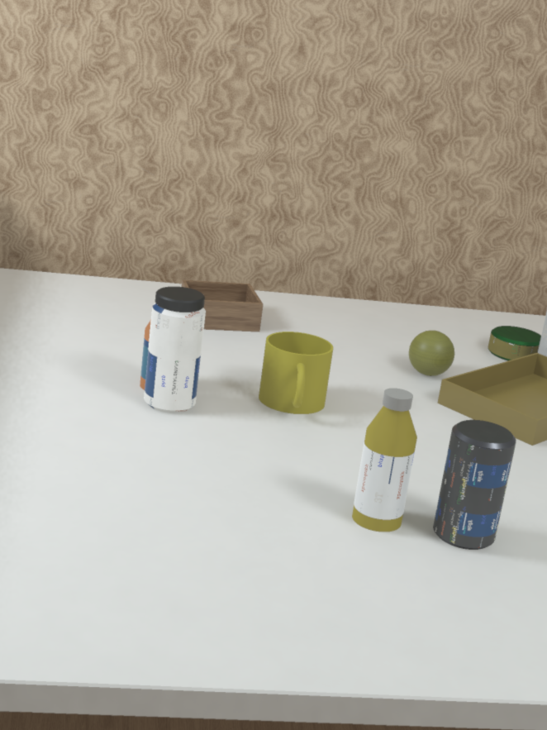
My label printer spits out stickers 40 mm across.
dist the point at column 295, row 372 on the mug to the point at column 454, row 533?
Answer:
352 mm
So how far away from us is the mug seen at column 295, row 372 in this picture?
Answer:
1442 mm
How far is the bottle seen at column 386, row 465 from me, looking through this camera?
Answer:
1165 mm
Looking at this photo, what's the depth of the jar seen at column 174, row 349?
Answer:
1380 mm
